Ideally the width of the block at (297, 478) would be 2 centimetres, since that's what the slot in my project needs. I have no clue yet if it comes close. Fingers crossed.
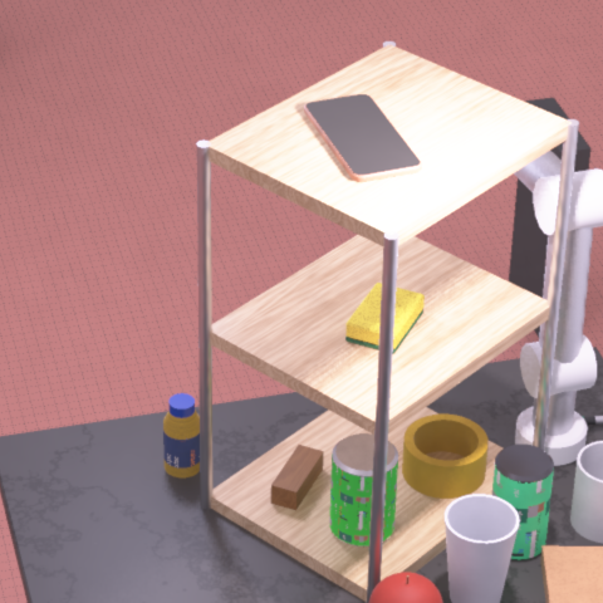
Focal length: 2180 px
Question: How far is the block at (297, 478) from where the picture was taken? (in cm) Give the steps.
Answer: Actual size ≈ 3.9 cm
Edges: (283, 467), (311, 486)
Size in the image = sqrt((311 - 283)^2 + (486 - 467)^2) = 34 px
Distance = focal length * actual size / size in the image = 2180 * 3.9 / 34 = 250.1 cm
